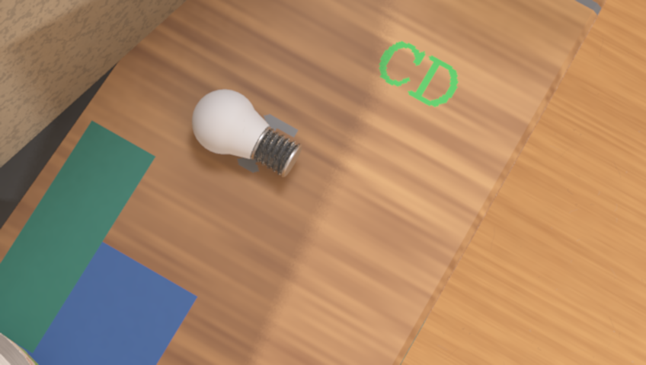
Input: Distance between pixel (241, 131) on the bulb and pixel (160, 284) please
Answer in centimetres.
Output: 5 centimetres.
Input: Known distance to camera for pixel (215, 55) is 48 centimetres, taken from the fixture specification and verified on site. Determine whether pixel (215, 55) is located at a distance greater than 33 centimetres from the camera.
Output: Yep.
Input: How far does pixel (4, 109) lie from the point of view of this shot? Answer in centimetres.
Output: 44 centimetres.
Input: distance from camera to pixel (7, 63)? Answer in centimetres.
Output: 41 centimetres.
